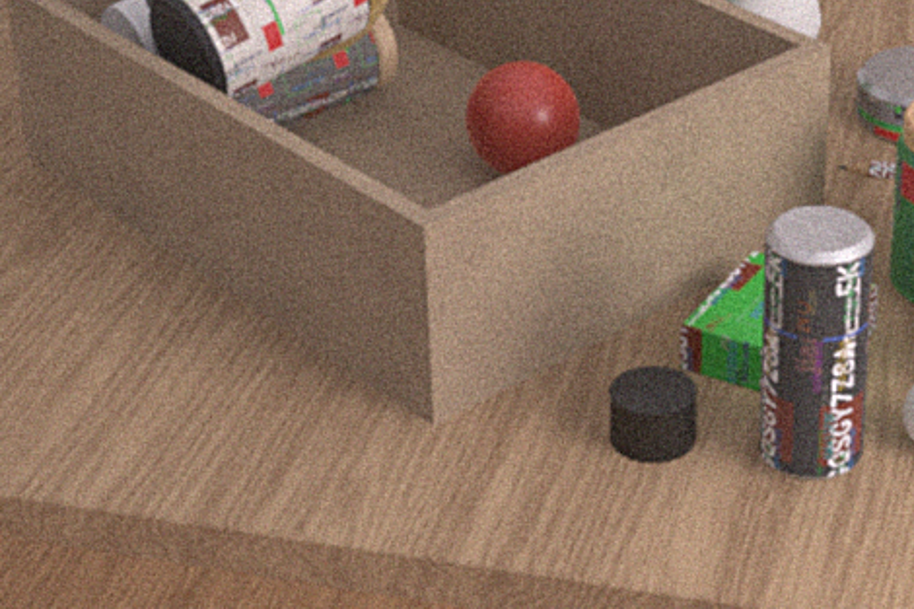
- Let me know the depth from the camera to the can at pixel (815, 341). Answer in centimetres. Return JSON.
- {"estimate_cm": 118}
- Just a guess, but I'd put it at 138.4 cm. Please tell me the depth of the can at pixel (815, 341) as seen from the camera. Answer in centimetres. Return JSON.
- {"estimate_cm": 118}
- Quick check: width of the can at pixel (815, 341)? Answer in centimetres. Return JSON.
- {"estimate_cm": 5.2}
